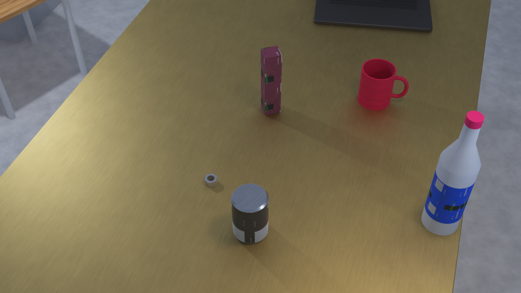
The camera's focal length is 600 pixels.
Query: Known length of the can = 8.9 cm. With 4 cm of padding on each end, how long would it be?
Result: Going by the figure you gave, it's 16.9 cm.
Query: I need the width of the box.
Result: 3.4 cm
